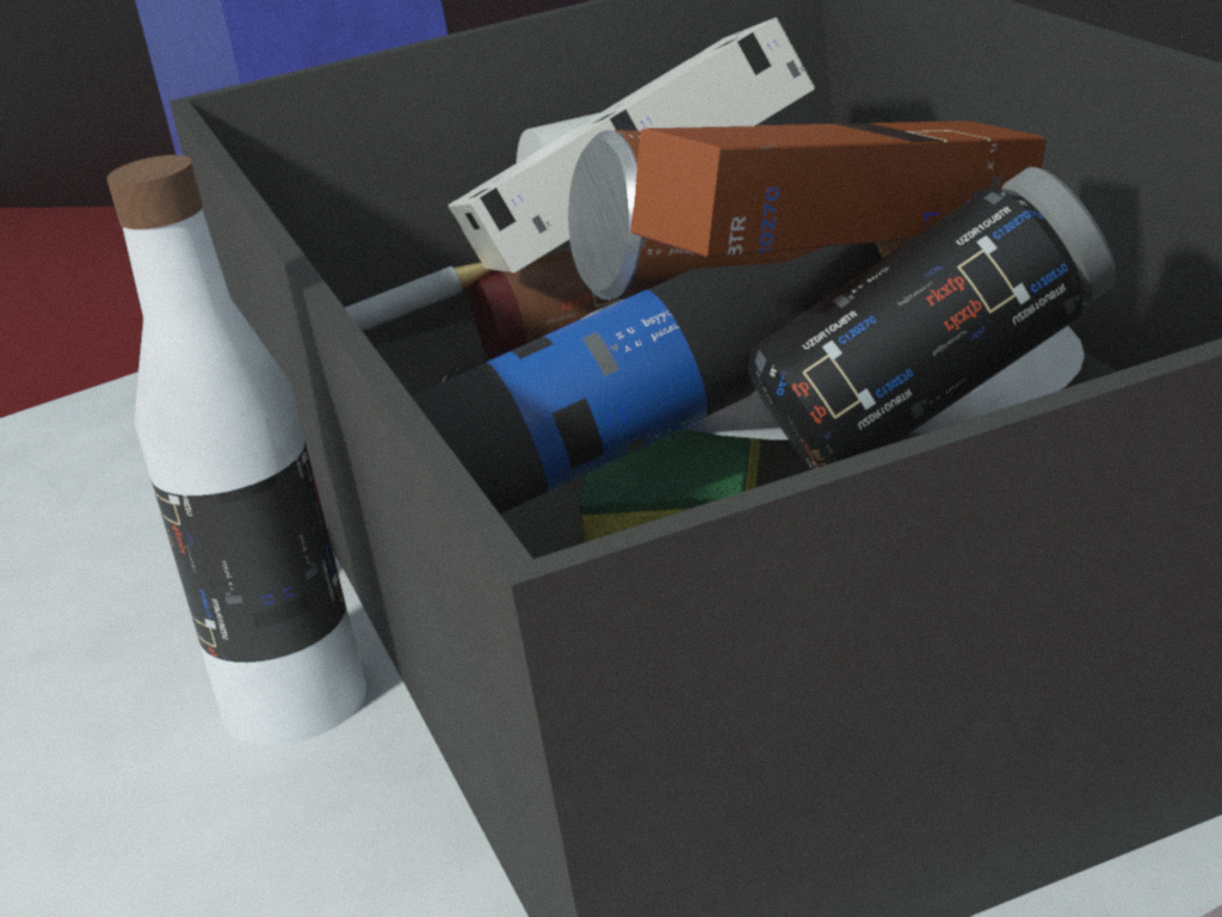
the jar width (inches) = 2.5
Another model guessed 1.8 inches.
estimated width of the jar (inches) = 2.5
